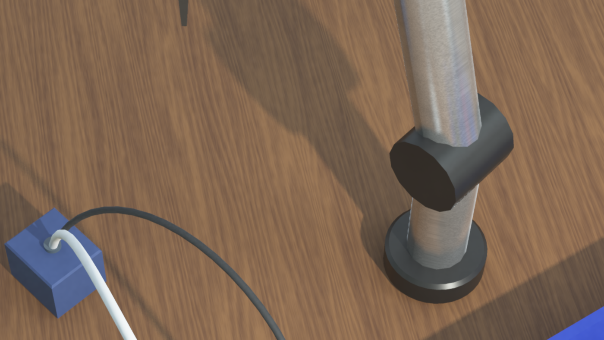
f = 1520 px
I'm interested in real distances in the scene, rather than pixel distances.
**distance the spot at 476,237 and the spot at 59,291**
The distance is about 0.43 metres.

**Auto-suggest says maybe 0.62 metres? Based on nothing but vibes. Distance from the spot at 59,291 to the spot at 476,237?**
Roughly 0.43 metres in a straight line.

